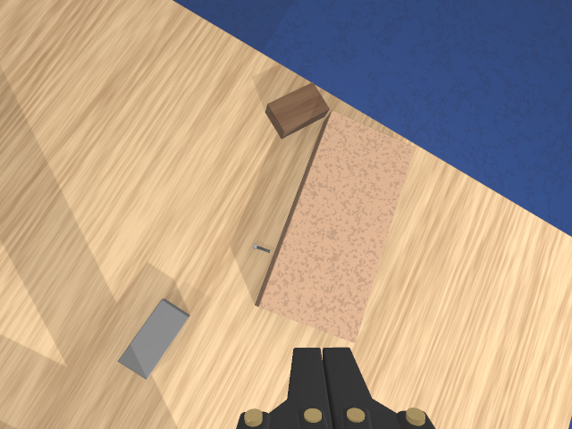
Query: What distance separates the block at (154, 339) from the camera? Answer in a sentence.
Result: The block at (154, 339) sits 14.2 in from the camera.
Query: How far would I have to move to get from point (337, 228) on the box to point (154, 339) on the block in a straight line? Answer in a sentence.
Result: In the real scene, point (337, 228) on the box and point (154, 339) on the block are separated by 8.6 in, point to point.
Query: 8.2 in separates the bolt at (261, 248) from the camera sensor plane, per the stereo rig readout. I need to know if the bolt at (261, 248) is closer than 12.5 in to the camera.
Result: yep
